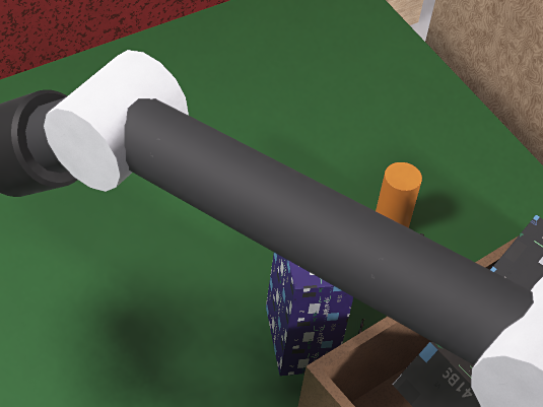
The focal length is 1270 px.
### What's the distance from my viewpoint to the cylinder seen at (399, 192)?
55.8 inches

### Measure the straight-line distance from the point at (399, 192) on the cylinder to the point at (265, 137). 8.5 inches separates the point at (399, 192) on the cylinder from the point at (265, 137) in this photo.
8.5 inches

